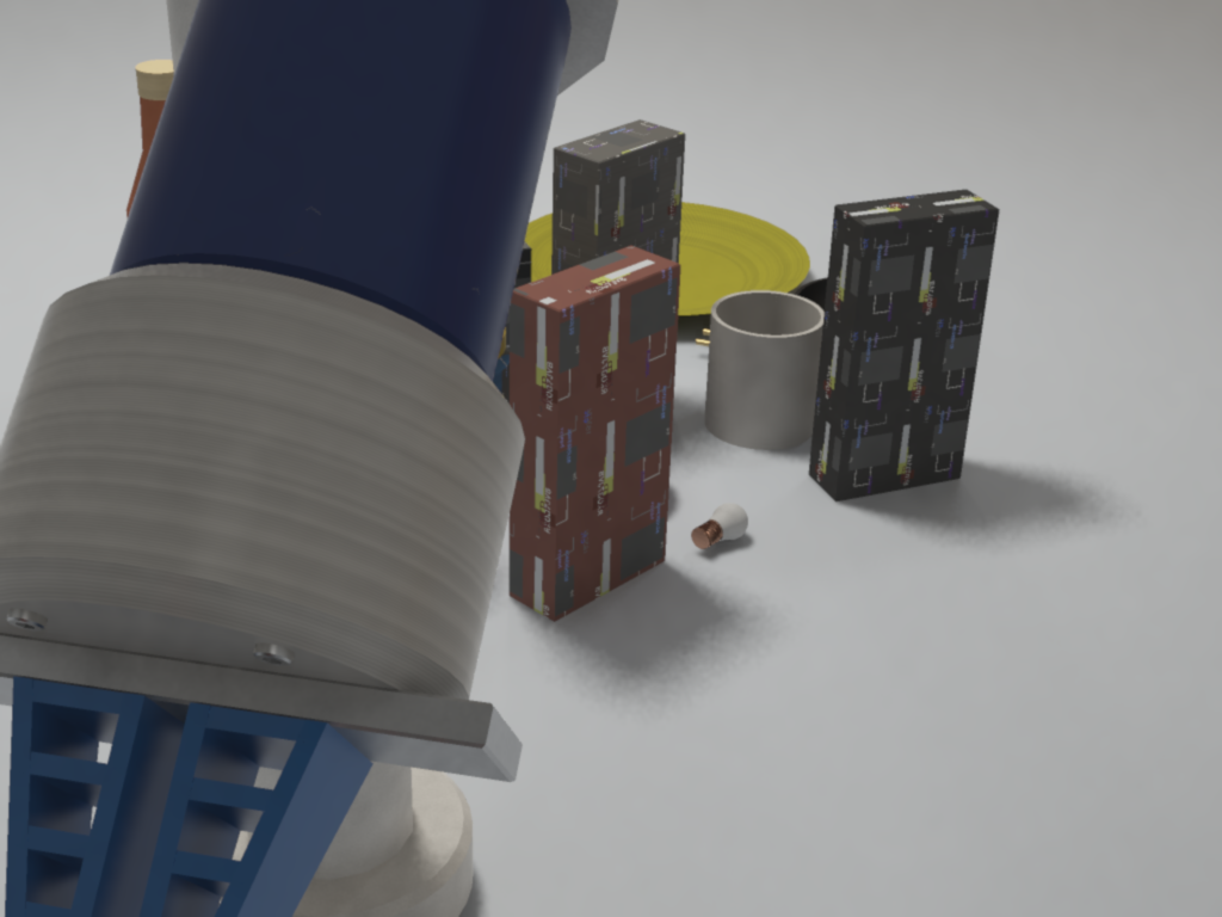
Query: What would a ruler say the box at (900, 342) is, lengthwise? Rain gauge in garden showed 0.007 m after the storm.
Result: 0.19 m, roughly.
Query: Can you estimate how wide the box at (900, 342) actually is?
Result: 0.099 m wide.
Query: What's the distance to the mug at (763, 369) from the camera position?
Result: The camera is 1.122 m from the mug at (763, 369).
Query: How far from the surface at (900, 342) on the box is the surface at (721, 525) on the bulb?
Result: Approximately 0.157 m.
